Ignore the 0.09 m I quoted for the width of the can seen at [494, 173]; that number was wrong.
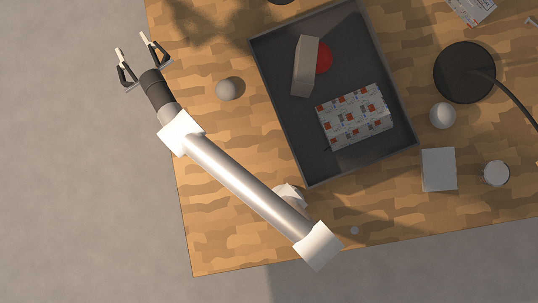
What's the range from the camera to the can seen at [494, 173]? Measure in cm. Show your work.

Actual size ≈ 6.4 cm
Endpoints: (494, 160), (494, 186)
Size in the image = 186 - 160 = 26 px
Focal length ≈ 1610 px
Depth = focal length * actual size / size in the image = 1610 * 6.4 / 26 = 396.3 cm
